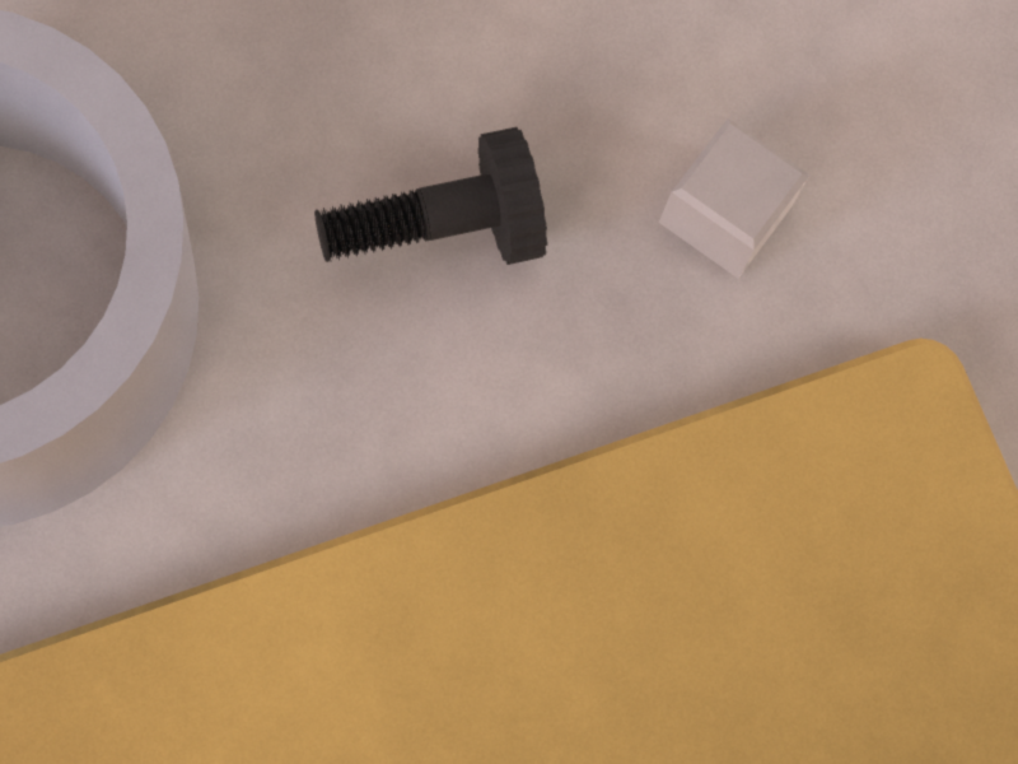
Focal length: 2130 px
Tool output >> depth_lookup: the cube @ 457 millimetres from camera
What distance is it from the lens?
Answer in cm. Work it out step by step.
Distance from the camera: about 45.7 cm (as stated)
Answer: 45.7 cm
